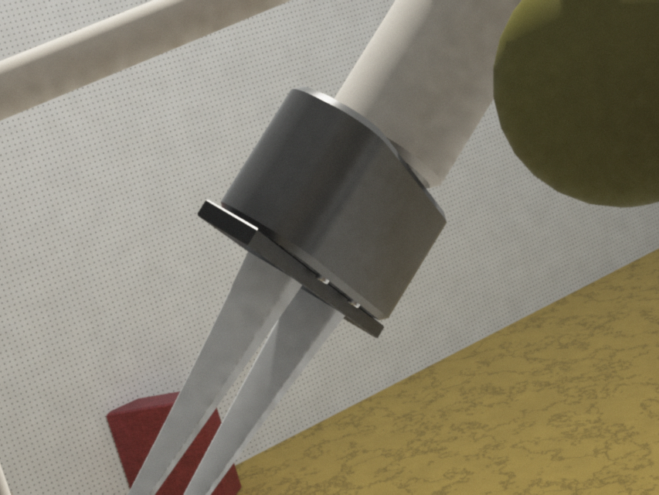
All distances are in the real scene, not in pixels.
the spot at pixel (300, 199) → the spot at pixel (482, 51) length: 9cm
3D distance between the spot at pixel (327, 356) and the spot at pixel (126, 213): 67.6cm
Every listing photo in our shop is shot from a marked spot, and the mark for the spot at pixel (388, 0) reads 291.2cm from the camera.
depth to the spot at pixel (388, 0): 291.2cm
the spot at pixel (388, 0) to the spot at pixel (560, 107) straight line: 272.8cm
